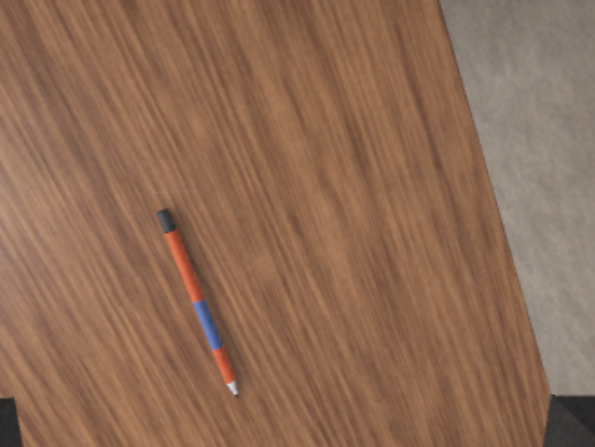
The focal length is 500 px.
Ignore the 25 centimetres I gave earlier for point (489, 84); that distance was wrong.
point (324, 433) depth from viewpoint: 37 centimetres
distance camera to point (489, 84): 102 centimetres
